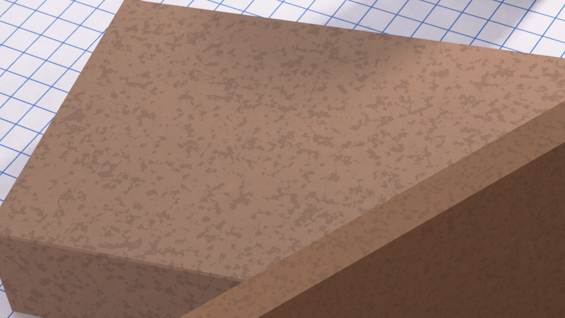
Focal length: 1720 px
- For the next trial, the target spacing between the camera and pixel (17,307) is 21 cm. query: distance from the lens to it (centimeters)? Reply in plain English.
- Pixel (17,307) sits about 65.4 centimeters away.
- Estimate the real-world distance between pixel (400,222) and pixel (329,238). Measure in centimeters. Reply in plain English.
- Somewhere around 1.9 centimeters.
